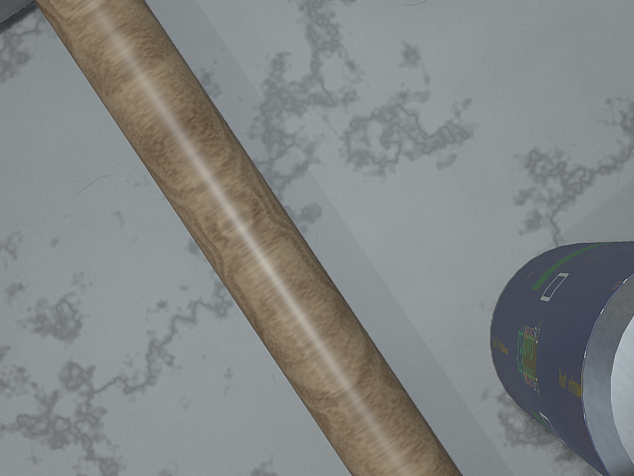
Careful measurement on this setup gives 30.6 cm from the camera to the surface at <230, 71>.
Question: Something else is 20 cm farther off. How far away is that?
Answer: 50.6 cm

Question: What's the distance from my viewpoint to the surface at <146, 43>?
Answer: 28.6 cm

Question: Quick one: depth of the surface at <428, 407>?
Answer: 30.4 cm

